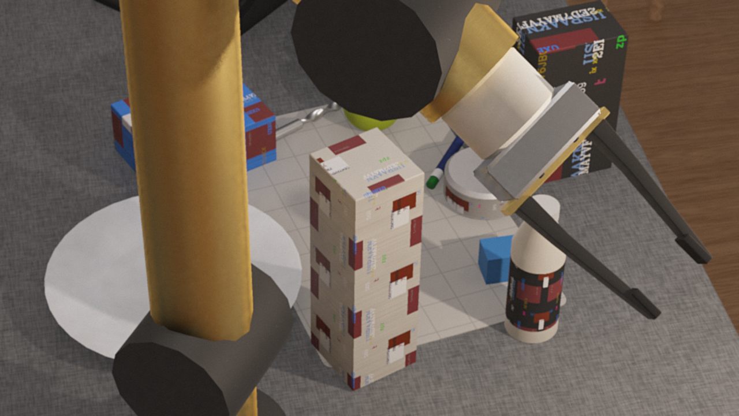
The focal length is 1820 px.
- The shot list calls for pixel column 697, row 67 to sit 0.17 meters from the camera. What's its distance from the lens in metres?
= 3.51
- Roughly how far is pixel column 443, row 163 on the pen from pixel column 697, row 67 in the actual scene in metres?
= 1.73
